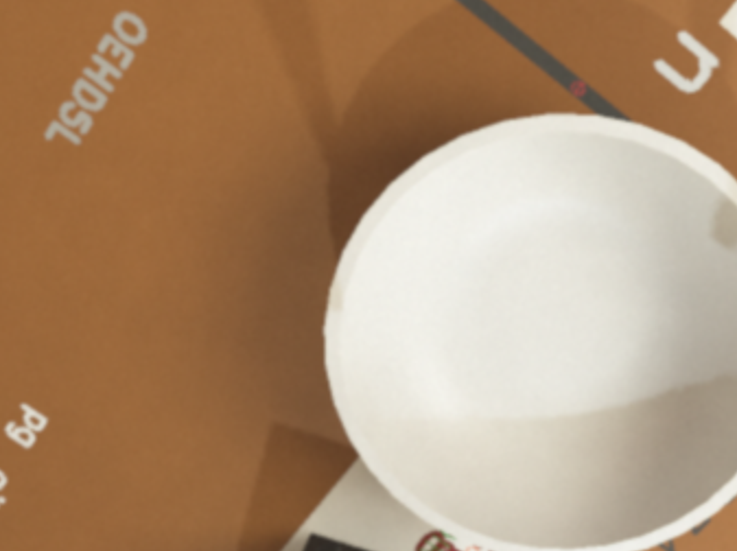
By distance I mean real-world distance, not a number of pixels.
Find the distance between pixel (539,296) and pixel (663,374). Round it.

~0.03 m

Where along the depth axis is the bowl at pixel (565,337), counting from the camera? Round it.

~0.18 m

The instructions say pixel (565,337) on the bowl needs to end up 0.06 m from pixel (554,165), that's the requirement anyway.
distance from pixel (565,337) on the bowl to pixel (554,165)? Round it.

~0.04 m

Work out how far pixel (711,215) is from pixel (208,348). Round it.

~0.12 m

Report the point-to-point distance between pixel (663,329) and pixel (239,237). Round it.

~0.1 m

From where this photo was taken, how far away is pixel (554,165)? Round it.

~0.16 m

